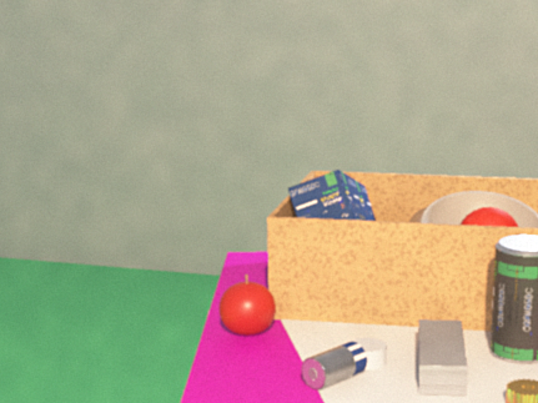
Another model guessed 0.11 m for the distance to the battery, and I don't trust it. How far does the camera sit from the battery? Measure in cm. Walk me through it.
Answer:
True size ≈ 6.7 cm
Edge pixels: (303, 377), (364, 353)
Size in pixels = √((364 - 303)² + (377 - 353)²) = 66 px
Focal length ≈ 1100 px
Depth = focal length × true size / size in pixels = 1100 × 6.7 / 66 = 111.7 cm
